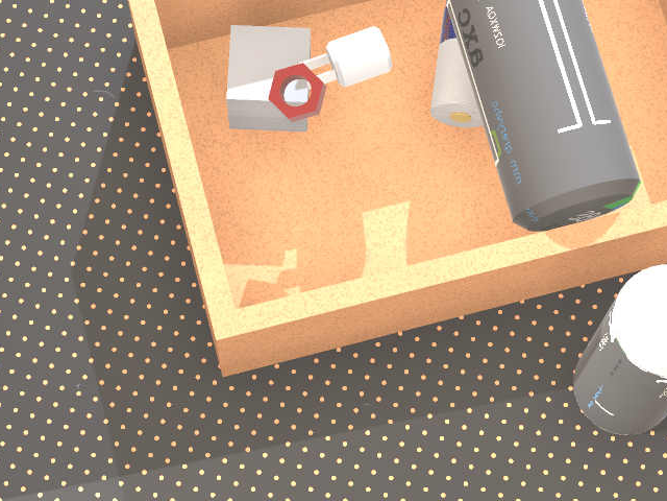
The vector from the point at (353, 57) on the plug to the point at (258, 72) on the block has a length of 0.053m.
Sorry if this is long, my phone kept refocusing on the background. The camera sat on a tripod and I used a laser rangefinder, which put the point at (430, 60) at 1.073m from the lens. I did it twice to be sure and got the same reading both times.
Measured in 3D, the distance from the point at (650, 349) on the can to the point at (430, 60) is 0.273m.
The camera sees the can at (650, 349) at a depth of 0.875m.
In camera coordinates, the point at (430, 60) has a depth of 1.073m.
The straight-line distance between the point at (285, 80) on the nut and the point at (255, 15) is 0.082m.
